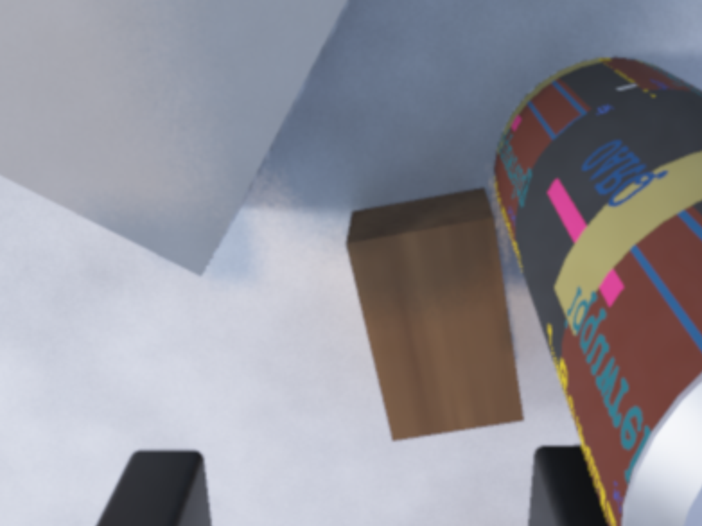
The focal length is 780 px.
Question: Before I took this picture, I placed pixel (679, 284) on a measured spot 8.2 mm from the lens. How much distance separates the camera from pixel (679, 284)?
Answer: I think there's been a mix-up: it looks like 8.2 centimeters, not 8.2 mm.

